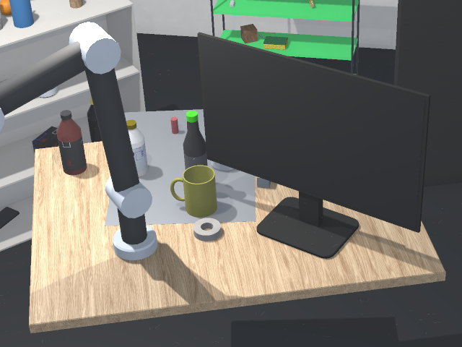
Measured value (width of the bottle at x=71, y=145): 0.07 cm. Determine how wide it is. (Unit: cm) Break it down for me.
0.07 cm can't be right, so I'll go by the picture.
Depth ≈ 277.2 cm
Edge pixels: (58, 144), (82, 140)
Size in the image = √((82 - 58)² + (144 - 140)²) = 24 px
Focal length ≈ 1010 px
Actual size = depth · size in the image / focal length = 277.2 · 24 / 1010 = 6.6 cm
